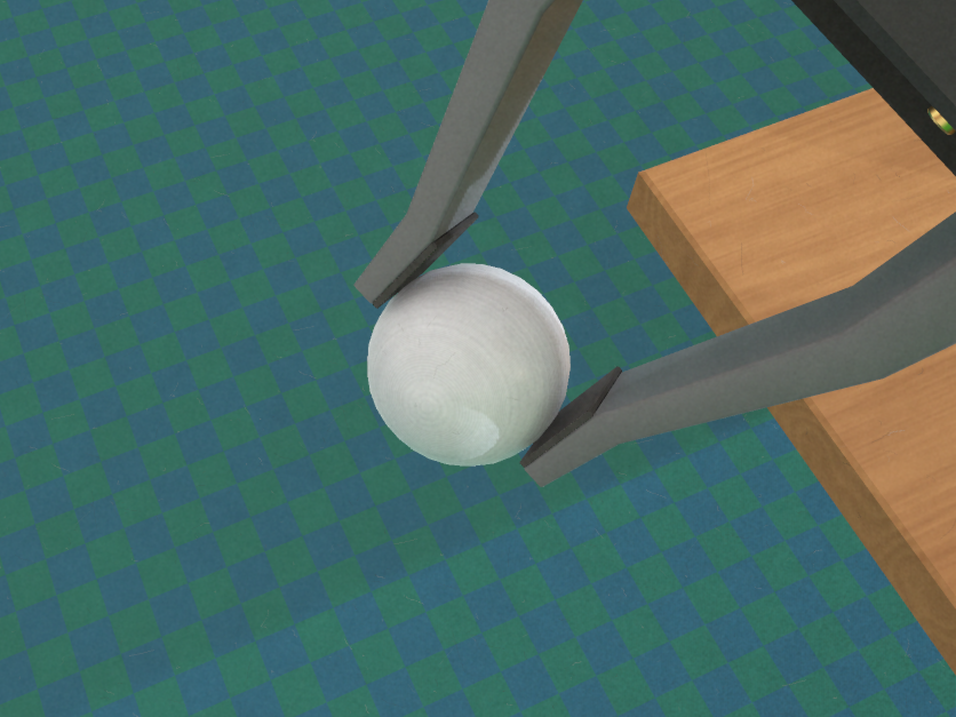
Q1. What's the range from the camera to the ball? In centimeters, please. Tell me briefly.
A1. 20.1 centimetres, roughly.

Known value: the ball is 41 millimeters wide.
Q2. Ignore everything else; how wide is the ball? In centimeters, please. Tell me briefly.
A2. 4.1 centimetres

